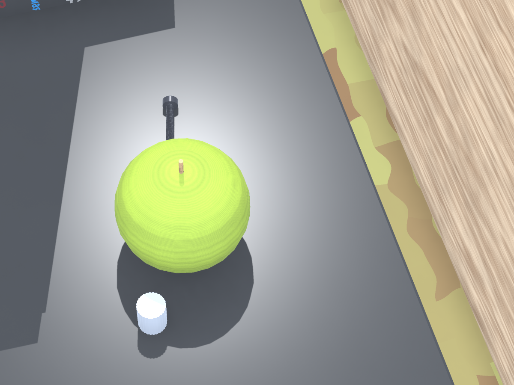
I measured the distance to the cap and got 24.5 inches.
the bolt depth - 27.7 inches
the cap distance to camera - 24.5 inches
